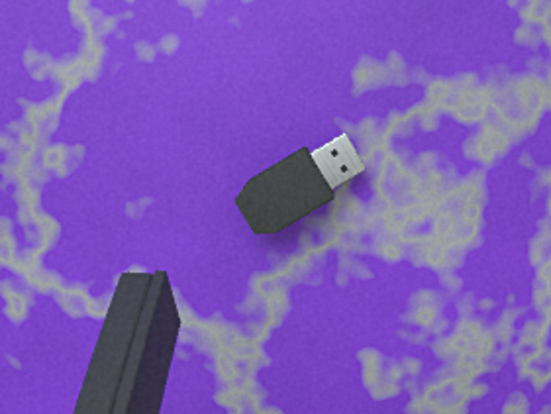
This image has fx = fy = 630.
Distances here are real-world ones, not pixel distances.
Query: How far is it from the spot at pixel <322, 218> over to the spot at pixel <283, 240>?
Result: About 1.4cm.
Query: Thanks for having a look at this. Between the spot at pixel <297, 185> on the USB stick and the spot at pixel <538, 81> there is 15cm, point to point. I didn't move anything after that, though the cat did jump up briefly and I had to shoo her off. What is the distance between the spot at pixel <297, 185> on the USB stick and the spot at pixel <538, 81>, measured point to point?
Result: 15cm.
